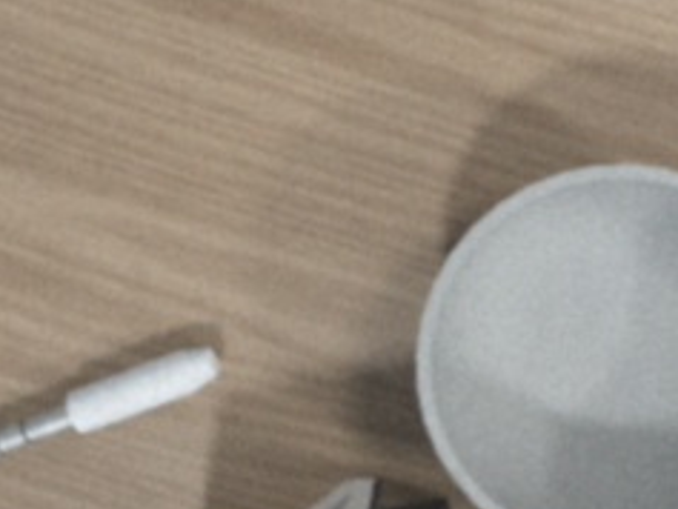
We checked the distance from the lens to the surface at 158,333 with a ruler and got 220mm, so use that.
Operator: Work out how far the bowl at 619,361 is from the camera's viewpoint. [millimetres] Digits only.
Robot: 206
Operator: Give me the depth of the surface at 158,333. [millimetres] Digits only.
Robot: 220
